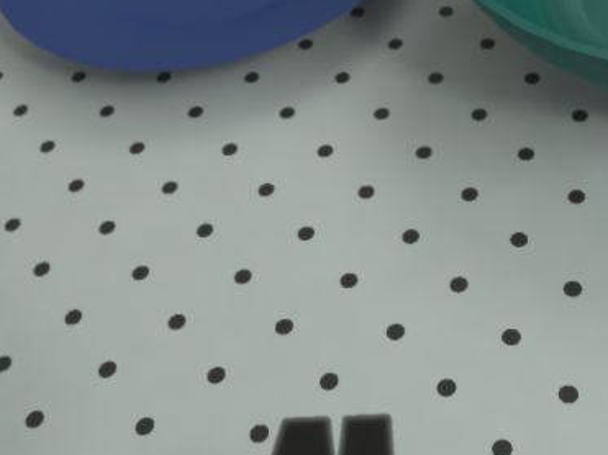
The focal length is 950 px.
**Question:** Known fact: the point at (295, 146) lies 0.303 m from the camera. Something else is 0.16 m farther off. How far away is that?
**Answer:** That comes to 0.463 m.

